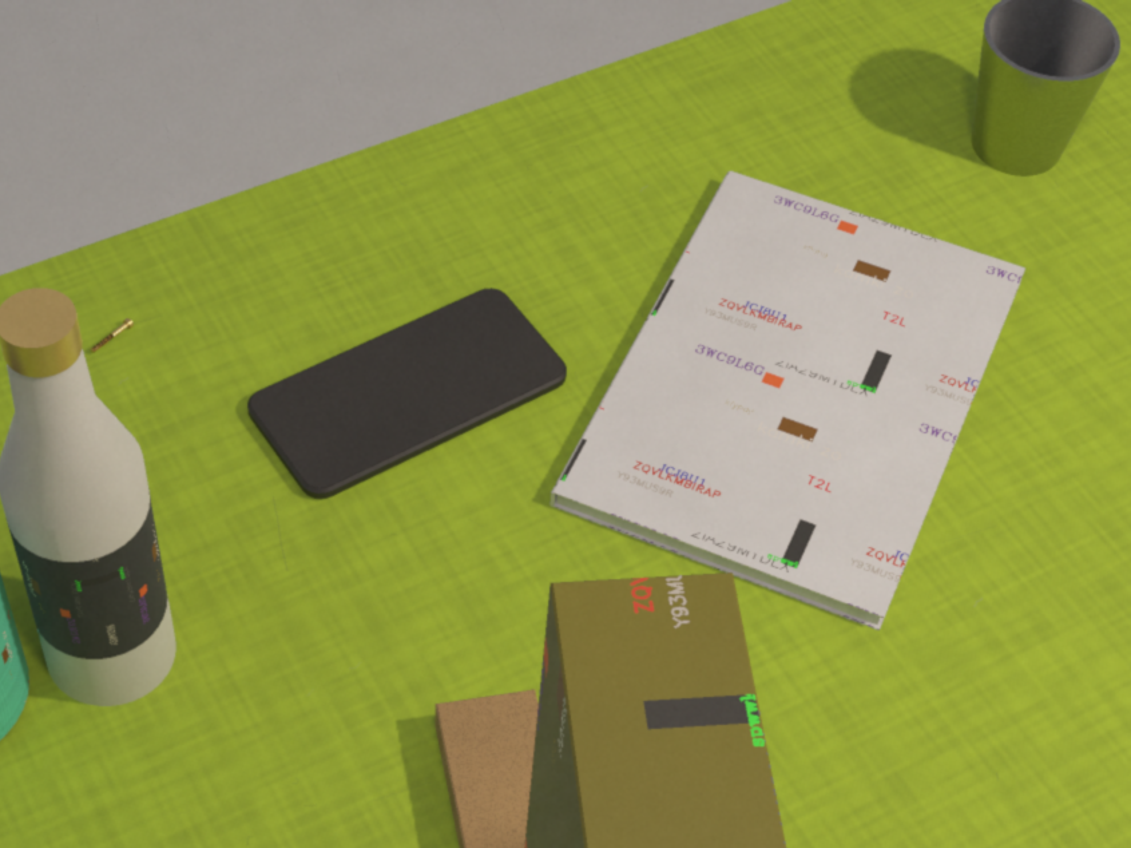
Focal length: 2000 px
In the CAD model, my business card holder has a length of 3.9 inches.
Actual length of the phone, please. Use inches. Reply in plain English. Around 6.1 inches, longest side.
